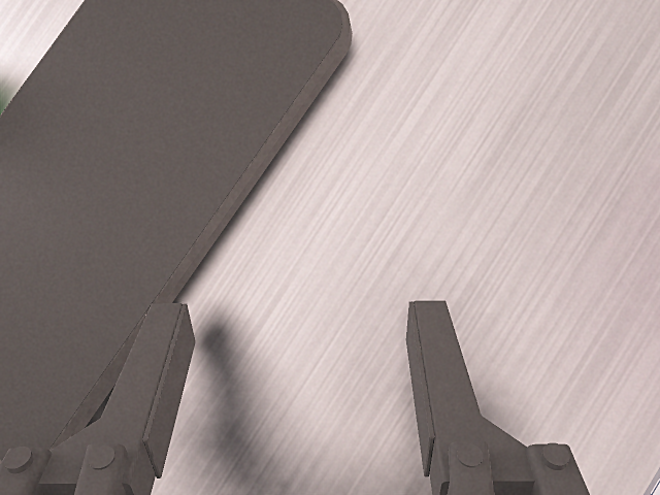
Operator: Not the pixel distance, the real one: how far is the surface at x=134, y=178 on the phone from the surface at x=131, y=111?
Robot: 2 cm
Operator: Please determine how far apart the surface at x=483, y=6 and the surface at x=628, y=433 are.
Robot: 12 cm
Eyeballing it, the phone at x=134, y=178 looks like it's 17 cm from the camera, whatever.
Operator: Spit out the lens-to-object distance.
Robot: 16 cm
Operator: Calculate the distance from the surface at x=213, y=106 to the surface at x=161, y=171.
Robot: 2 cm
